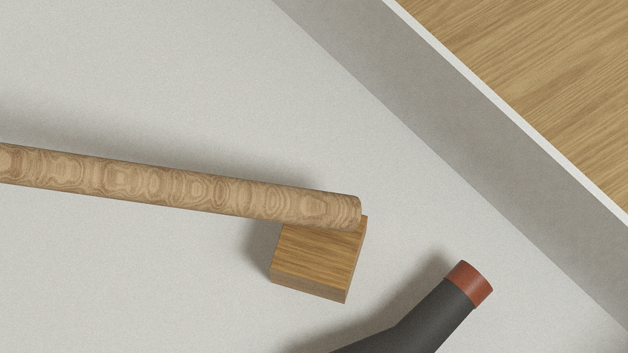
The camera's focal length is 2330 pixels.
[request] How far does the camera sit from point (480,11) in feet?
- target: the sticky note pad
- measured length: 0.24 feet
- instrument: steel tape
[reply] 5.4 feet
